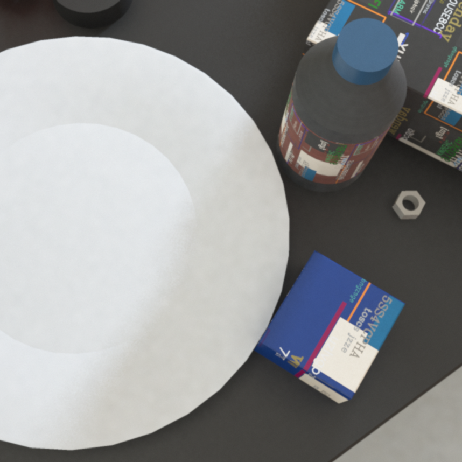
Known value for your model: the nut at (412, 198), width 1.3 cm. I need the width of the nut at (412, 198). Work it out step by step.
Actual span ≈ 1.3 cm (your figure)
No estimate is needed, so the answer is 1.3 cm.
